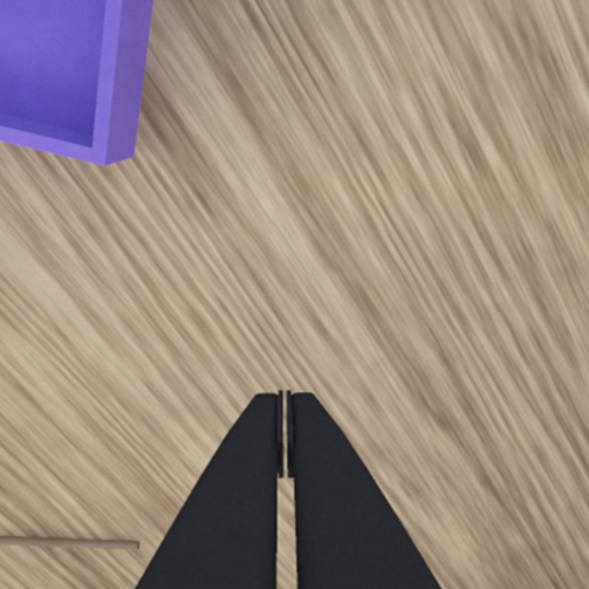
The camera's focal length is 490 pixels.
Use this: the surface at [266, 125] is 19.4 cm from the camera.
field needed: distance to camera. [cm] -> 19.4 cm
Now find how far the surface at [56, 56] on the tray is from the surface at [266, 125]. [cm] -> 8.2 cm
